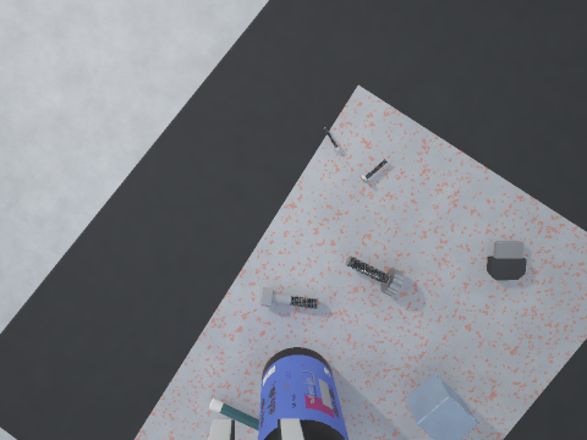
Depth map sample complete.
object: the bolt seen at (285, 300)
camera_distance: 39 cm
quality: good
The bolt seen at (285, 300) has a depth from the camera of 39 cm.
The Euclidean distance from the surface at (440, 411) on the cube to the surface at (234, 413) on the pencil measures 19 cm.
